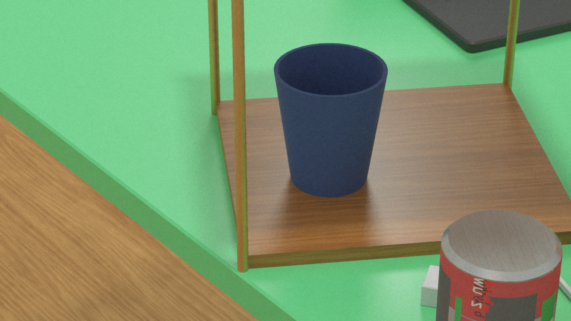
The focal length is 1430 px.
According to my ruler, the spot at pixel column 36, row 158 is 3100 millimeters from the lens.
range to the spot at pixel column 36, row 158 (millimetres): 3100
